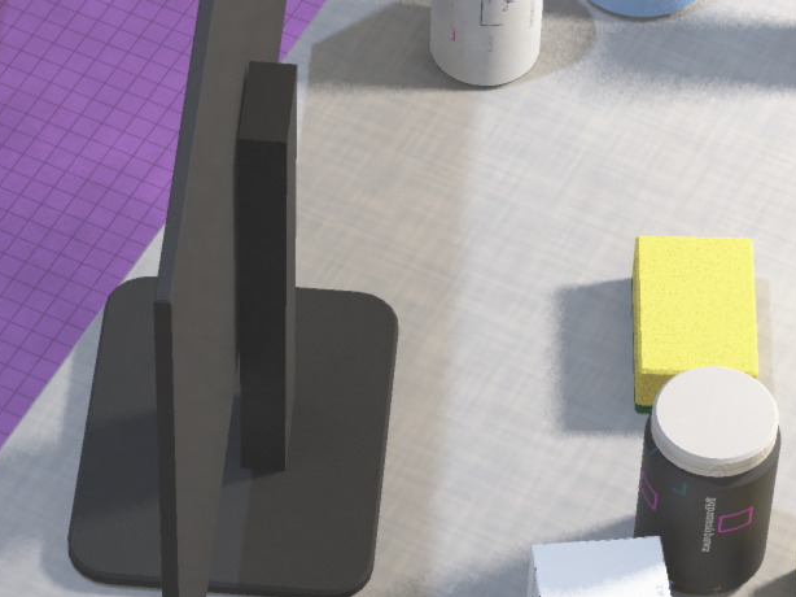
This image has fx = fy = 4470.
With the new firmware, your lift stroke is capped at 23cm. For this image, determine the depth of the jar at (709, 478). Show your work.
Real size ≈ 7.0 cm
Edge pixels: (641, 473), (772, 488)
Size in pixels = √((772 − 641)² + (488 − 473)²) = 132 px
Distance = focal length × real size ÷ size in pixels = 4470 × 7.0 ÷ 132 = 237.0 cm
